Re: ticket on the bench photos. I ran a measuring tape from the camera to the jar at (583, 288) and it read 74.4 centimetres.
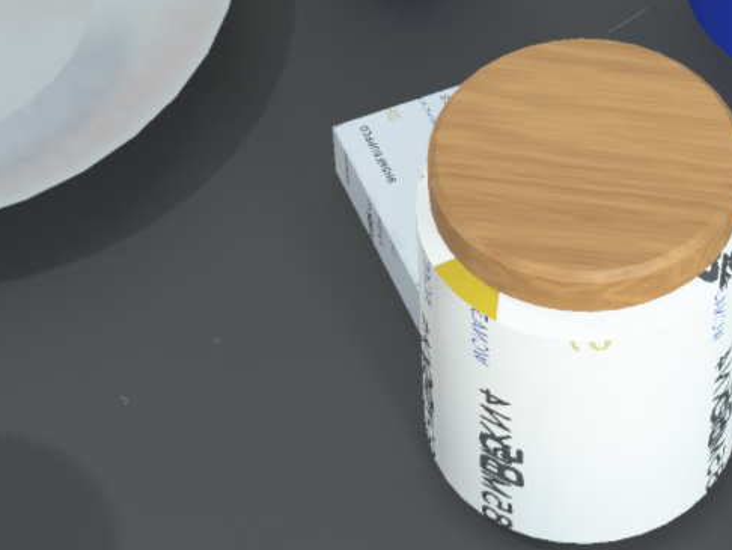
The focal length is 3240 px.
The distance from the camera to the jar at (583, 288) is 74.4 centimetres.
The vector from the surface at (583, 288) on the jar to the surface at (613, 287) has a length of 0.7 centimetres.
